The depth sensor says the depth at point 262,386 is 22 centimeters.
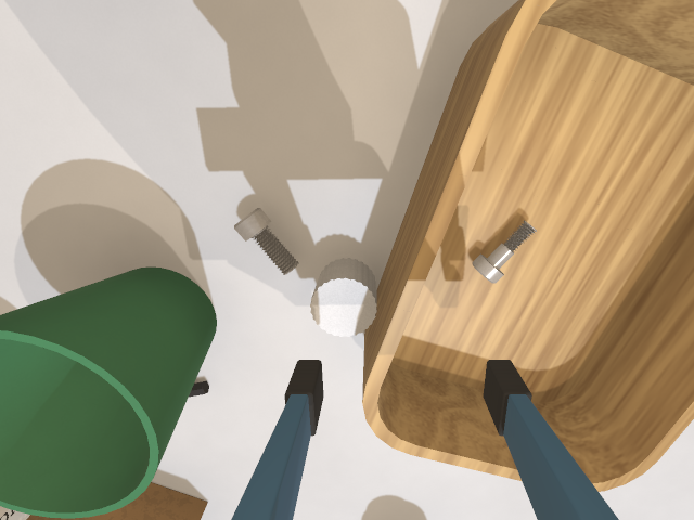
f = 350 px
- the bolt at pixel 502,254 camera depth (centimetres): 16
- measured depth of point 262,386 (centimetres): 22
